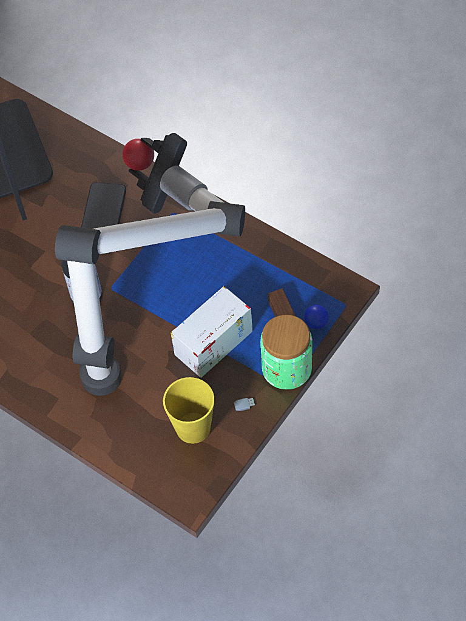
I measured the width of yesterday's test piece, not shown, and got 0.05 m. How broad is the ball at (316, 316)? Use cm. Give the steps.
Distance ~ 227.7 cm
Opposite edges: (304, 317), (328, 317)
Apparent span = 328 - 304 = 24 px
Focal length ~ 1300 px
Real span = distance * apparent span / focal length = 227.7 * 24 / 1300 = 4.2 cm
